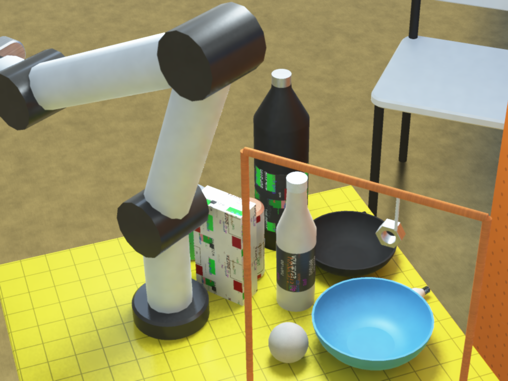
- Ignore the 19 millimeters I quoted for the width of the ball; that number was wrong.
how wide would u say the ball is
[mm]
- 57 millimetres
